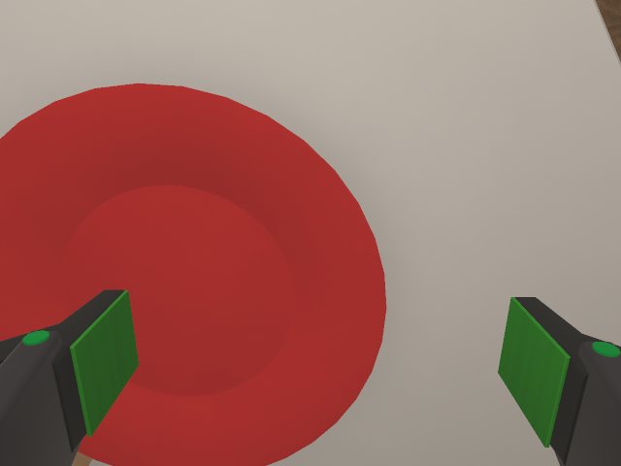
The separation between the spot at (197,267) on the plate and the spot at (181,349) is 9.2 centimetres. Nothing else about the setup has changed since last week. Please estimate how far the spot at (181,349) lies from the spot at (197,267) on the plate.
9.2 centimetres
